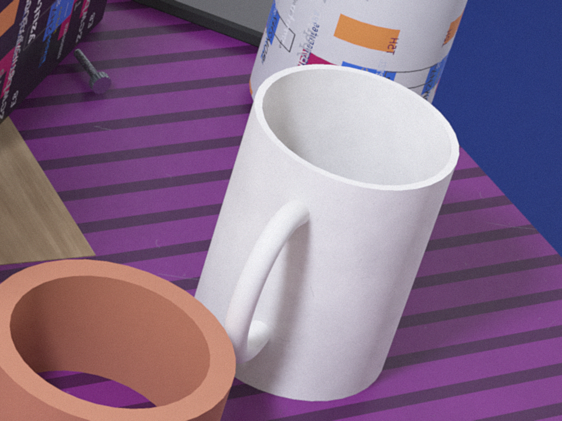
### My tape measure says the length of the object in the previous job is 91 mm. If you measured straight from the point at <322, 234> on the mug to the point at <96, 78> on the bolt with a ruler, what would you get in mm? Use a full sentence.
The distance from the point at <322, 234> on the mug to the point at <96, 78> on the bolt is 217 mm.

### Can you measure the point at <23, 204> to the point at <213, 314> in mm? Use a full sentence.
A string stretched from the point at <23, 204> to the point at <213, 314> would measure 109 mm.

